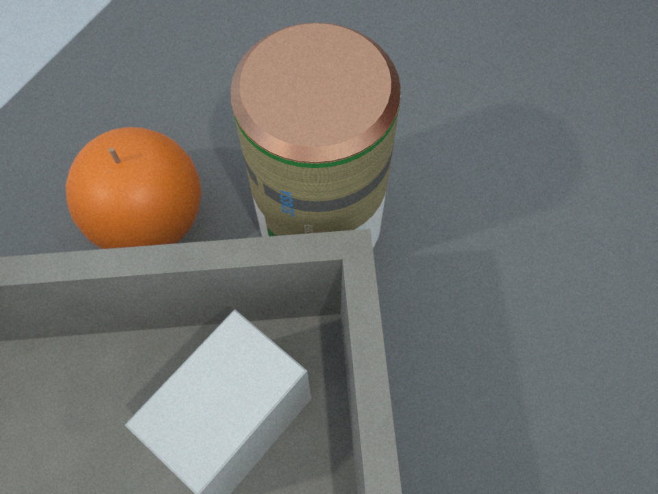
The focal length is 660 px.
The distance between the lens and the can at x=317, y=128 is 24.5cm.
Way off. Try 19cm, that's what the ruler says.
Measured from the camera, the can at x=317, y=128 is 19cm away.
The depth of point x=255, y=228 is 28.2cm.
